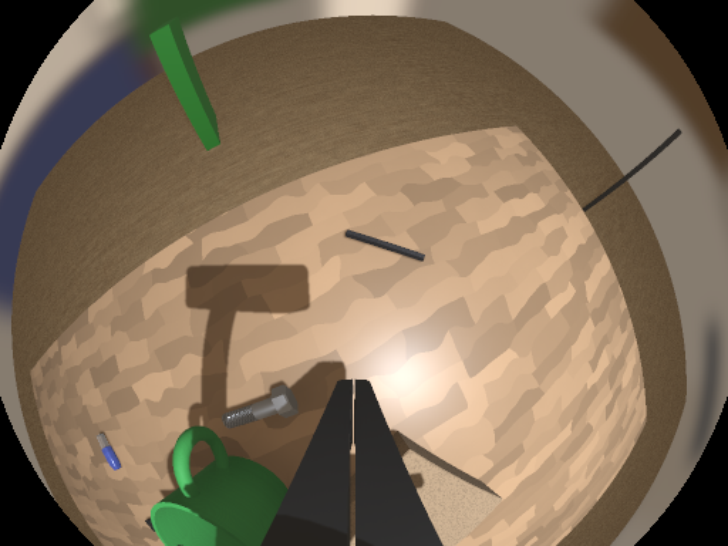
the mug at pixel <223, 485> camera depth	82 mm
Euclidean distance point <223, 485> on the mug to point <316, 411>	83 mm
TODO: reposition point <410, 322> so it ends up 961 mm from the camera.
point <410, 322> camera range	165 mm
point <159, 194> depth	1080 mm
